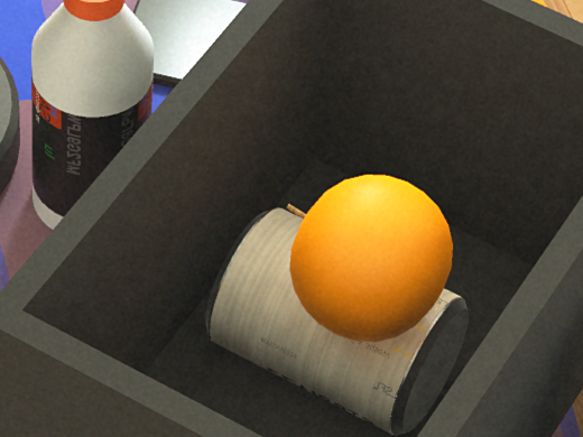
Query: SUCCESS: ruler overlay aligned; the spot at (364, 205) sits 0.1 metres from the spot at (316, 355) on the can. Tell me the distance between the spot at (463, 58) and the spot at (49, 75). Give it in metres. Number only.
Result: 0.2
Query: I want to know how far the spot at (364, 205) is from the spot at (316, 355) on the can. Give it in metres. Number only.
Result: 0.1
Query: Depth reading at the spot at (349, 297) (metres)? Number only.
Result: 1.2
